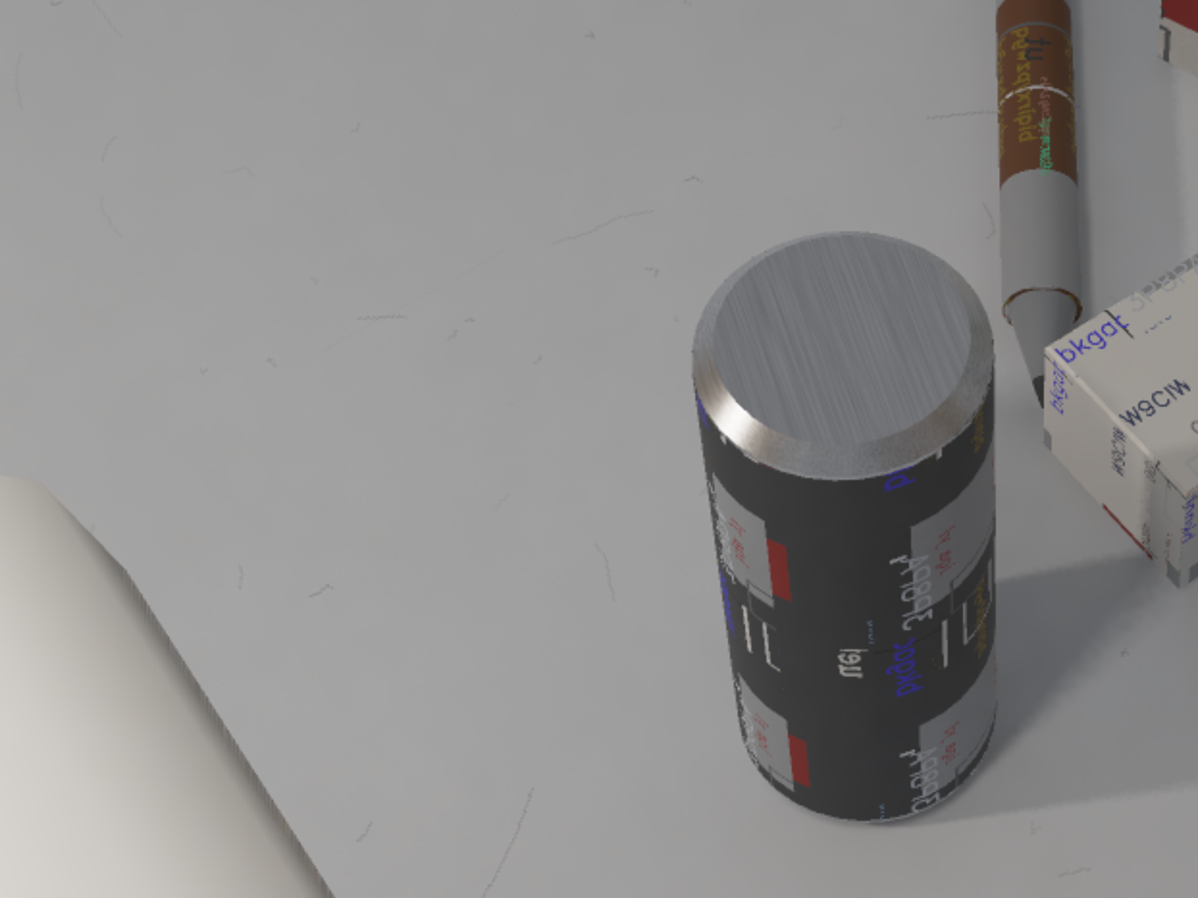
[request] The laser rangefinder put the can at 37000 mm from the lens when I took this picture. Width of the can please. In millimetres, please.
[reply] ~51 mm
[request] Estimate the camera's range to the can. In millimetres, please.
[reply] About 587 mm, going by the photo. Is 37000 mm a typo?
